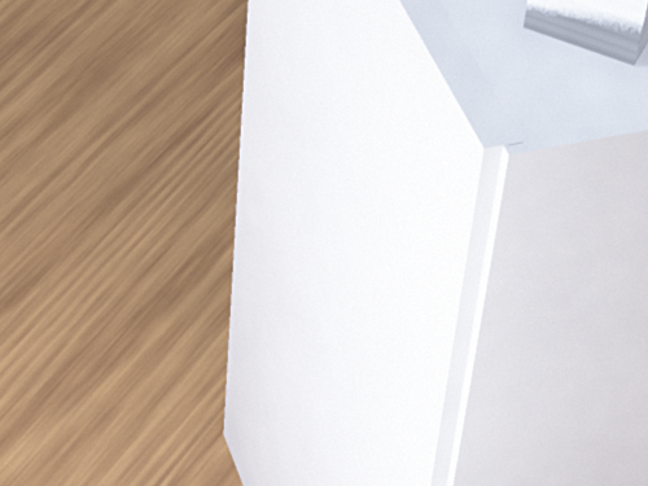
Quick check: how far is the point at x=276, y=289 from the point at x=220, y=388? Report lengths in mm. 162 mm
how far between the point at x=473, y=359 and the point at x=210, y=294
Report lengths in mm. 387 mm
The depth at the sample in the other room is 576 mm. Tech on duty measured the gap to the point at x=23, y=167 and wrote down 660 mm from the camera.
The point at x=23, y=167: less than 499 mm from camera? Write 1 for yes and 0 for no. 0
